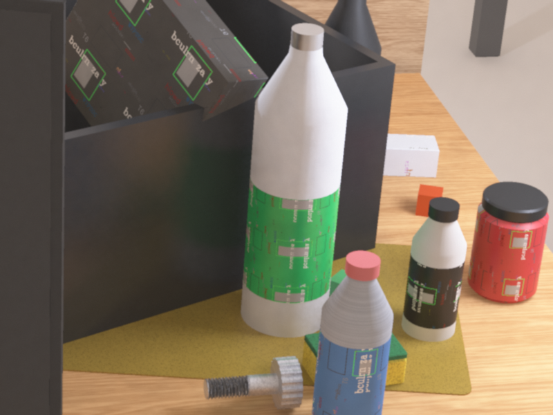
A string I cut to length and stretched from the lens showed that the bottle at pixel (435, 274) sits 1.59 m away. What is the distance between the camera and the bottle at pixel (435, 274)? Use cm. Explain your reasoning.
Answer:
Depth = 159.0 cm (given)
So the depth is 159.0 cm.
